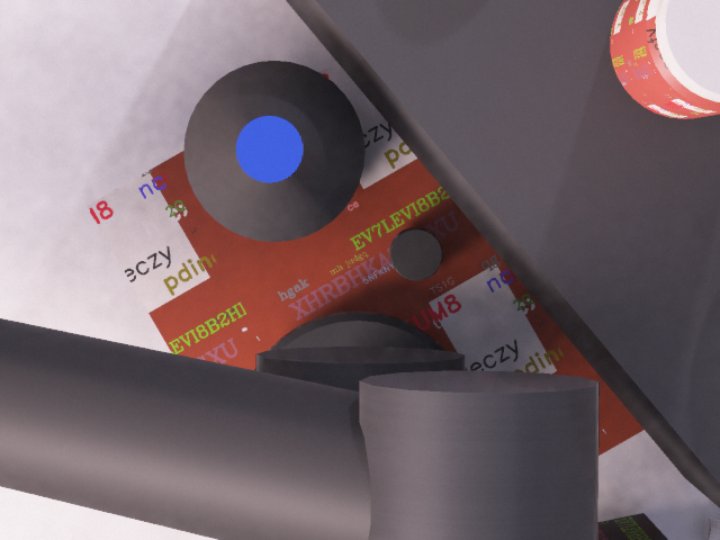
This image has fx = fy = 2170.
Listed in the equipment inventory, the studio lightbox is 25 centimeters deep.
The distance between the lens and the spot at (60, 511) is 129 centimeters.
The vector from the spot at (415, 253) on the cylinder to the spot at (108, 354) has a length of 27 centimeters.
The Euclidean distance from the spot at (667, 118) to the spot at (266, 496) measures 25 centimeters.
